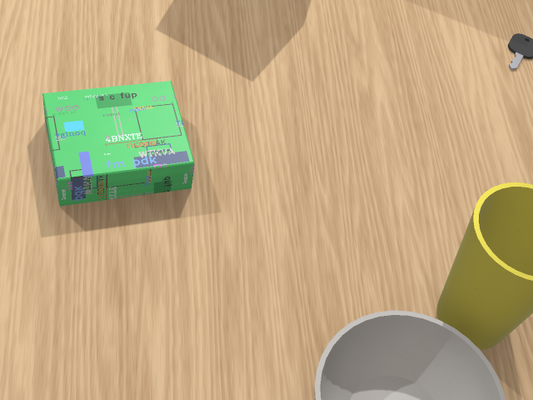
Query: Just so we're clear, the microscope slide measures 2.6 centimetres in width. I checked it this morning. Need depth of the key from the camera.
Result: around 71.3 centimetres
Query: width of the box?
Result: around 8.8 centimetres
